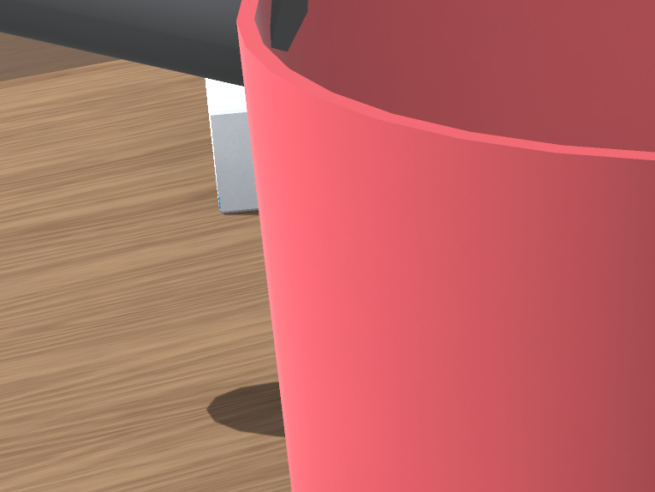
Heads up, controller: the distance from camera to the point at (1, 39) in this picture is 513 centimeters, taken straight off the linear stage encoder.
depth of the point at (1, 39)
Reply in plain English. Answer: In camera coordinates, the point at (1, 39) has a depth of 513 centimeters.
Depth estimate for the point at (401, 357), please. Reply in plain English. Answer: Along the camera's viewing axis, the point at (401, 357) is 41.2 centimeters out.
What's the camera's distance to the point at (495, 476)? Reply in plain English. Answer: Relative to the camera, the point at (495, 476) sits at a depth of 40.7 centimeters.
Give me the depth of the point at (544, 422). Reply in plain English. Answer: The depth at the point at (544, 422) is 39.5 centimeters.
